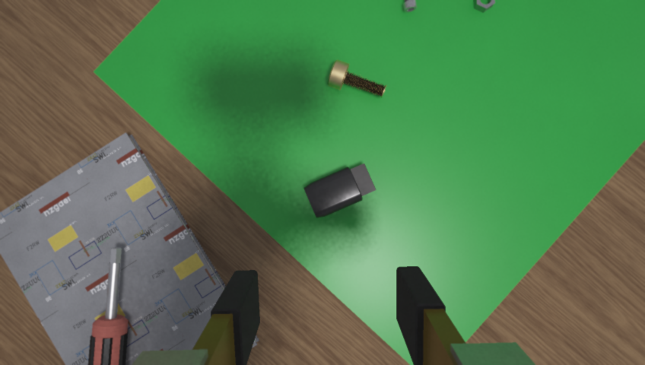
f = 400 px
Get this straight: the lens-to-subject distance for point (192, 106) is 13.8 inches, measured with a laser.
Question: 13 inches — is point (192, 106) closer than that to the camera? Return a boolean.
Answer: false

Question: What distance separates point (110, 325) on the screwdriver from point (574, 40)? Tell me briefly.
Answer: 17.8 inches

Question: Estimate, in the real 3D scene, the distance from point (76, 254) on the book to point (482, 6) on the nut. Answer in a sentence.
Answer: I get 15.9 inches.

